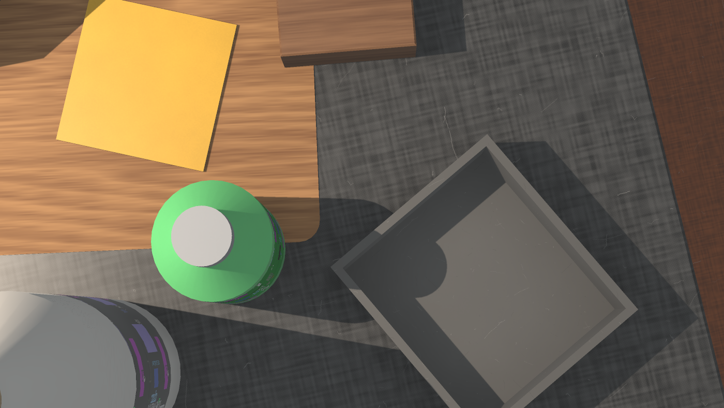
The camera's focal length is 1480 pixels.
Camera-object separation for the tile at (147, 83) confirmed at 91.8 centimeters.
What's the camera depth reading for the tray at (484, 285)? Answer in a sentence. In camera coordinates, the tray at (484, 285) has a depth of 90.5 centimeters.
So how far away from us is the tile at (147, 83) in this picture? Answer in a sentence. Measured from the camera, the tile at (147, 83) is 91.8 centimeters away.
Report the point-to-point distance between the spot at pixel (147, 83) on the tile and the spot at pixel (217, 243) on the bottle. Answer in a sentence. Measured point to point, the spot at pixel (147, 83) on the tile and the spot at pixel (217, 243) on the bottle are 19.2 centimeters apart.
